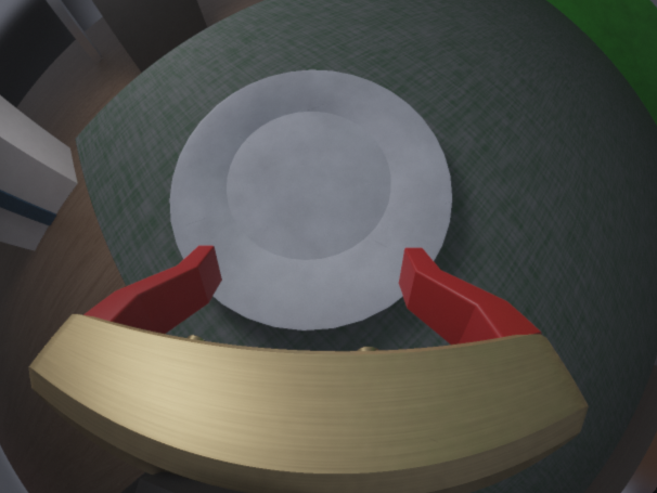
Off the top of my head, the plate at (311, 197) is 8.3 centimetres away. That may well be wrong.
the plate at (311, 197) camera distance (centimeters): 22.1
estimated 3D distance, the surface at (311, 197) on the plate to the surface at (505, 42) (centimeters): 50.4
